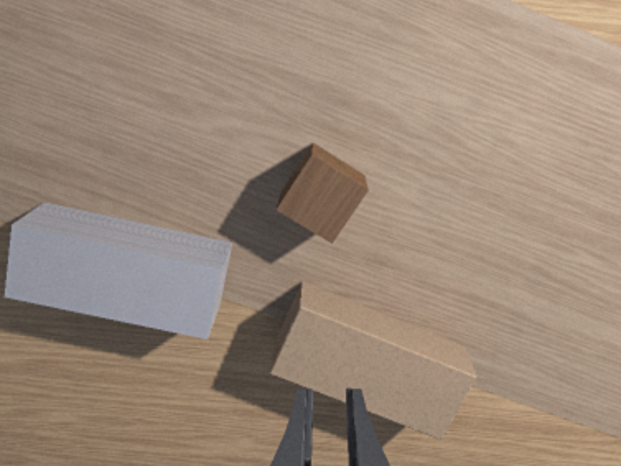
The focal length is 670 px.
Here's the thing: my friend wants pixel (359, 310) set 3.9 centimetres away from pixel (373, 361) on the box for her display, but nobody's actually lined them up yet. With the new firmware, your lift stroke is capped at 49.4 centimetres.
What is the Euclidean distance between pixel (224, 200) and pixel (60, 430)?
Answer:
18.4 centimetres
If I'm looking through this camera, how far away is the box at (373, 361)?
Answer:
36.5 centimetres
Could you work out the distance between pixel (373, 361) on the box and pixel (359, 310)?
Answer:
3.2 centimetres
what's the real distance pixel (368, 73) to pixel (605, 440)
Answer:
27.1 centimetres
